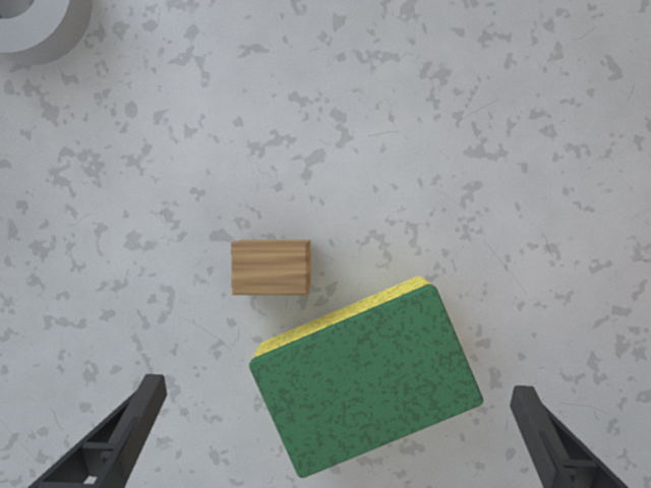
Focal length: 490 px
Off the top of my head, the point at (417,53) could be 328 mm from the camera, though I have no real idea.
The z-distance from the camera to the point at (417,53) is 237 mm.
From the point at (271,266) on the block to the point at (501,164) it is 124 mm.
